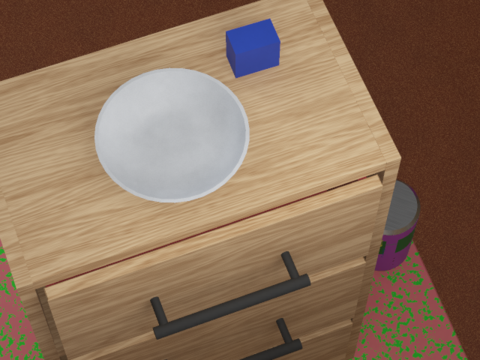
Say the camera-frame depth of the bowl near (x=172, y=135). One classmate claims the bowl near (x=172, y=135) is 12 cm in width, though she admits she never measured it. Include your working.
Physical span ≈ 12.6 cm
Edge pixels: (94, 135), (249, 135)
Span in pixels = 249 − 94 = 155 px
Focal length ≈ 1280 px
Depth = focal length × physical span / span in pixels = 1280 × 12.6 / 155 = 104.1 cm
